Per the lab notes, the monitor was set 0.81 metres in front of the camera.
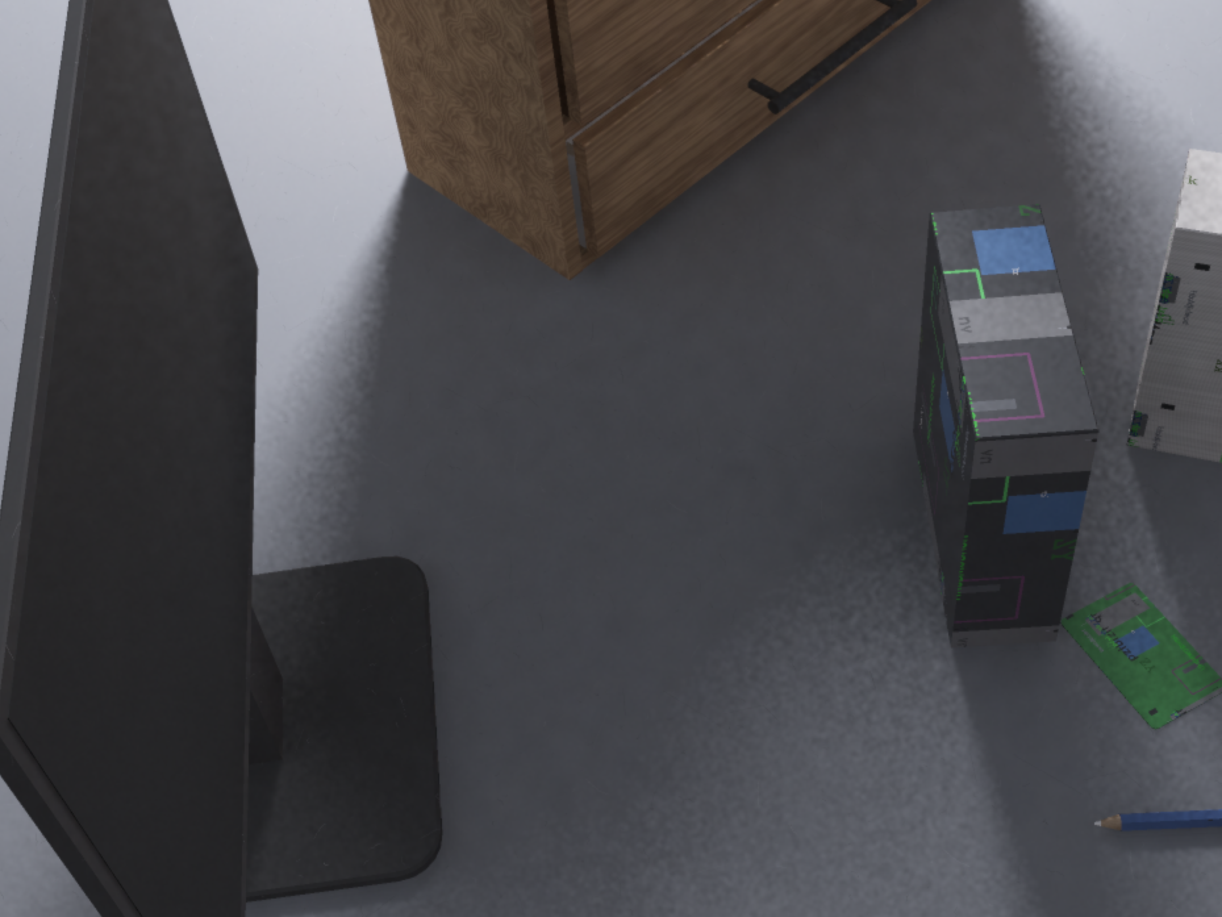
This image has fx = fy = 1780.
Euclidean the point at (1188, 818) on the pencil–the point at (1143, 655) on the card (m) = 0.109
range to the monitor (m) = 0.81
